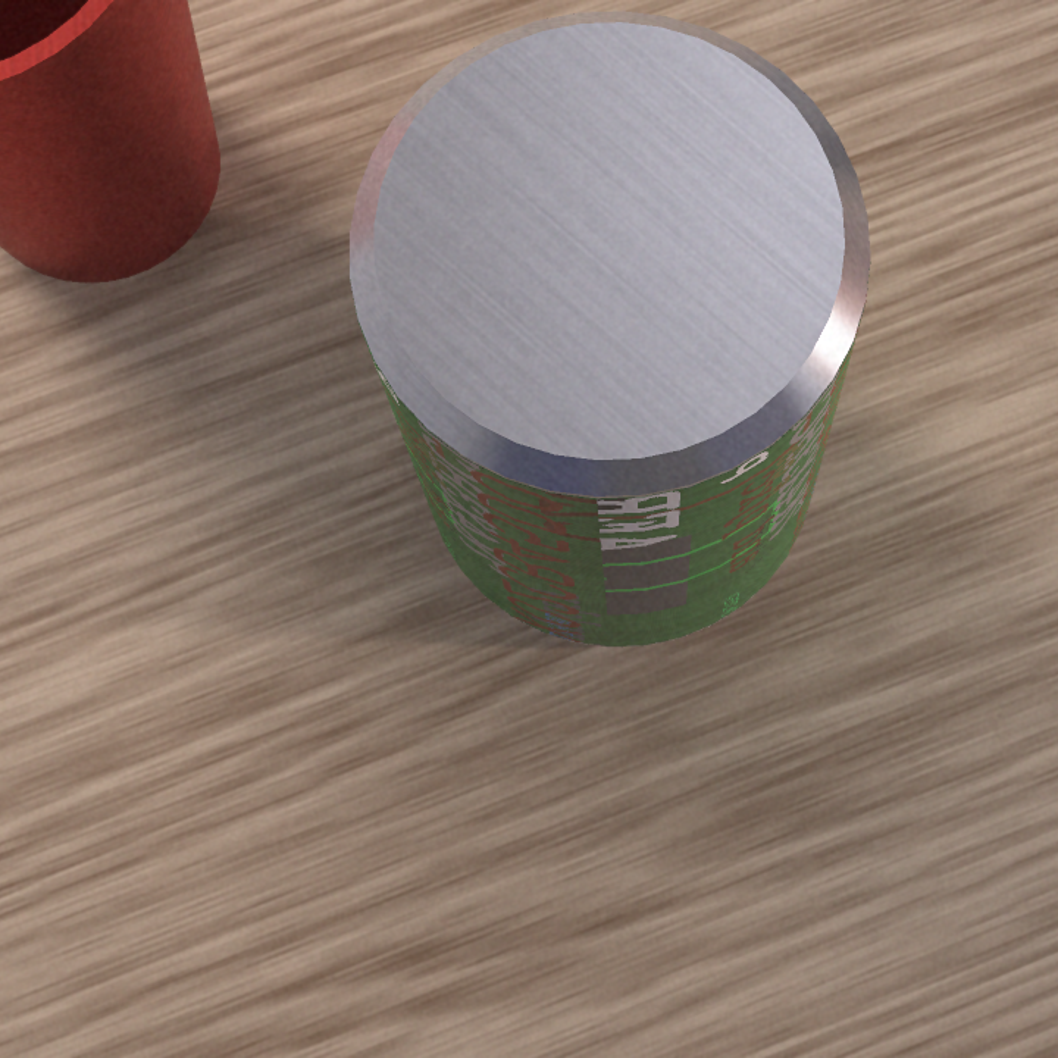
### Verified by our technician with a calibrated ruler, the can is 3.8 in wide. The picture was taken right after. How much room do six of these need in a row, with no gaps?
22.8 in

